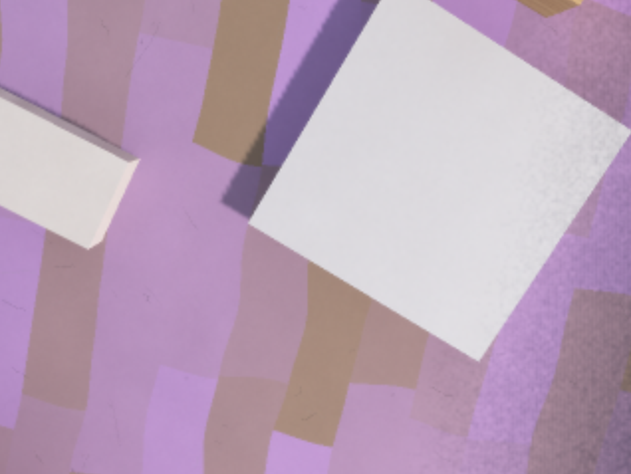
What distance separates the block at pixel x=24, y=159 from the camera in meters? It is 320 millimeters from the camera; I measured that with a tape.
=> 0.32
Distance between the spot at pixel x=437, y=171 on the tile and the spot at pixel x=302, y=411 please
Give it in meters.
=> 0.098
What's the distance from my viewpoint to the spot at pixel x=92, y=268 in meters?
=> 0.342
